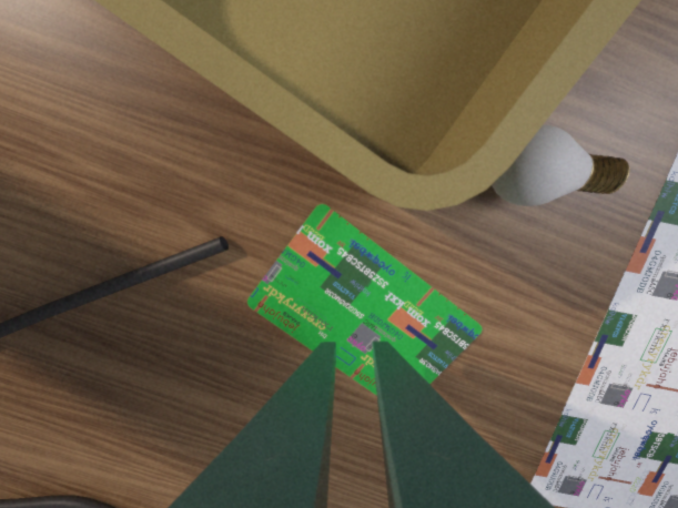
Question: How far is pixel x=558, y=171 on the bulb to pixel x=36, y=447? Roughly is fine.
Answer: Going straight from pixel x=558, y=171 on the bulb to pixel x=36, y=447 covers 26 cm.

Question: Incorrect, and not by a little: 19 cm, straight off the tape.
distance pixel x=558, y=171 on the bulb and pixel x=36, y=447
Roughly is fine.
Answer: The Euclidean distance from pixel x=558, y=171 on the bulb to pixel x=36, y=447 measures 19 cm.

